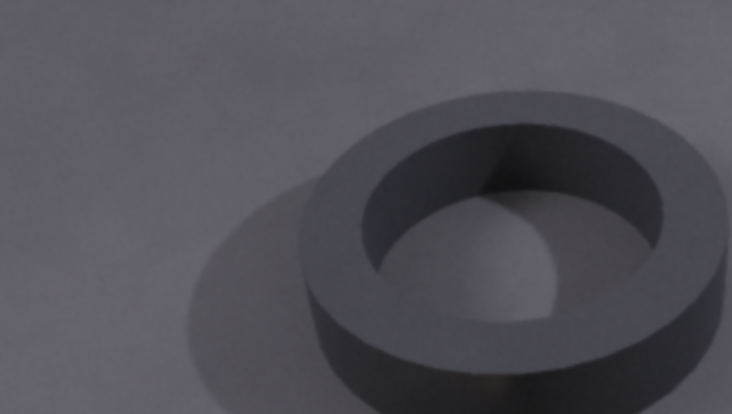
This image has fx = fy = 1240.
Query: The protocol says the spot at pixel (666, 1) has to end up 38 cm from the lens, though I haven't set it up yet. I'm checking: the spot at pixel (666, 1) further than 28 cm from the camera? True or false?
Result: true
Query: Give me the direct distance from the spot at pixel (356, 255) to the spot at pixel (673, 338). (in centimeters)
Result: around 7.9 cm
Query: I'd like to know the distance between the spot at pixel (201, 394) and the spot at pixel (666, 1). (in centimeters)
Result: around 21.6 cm
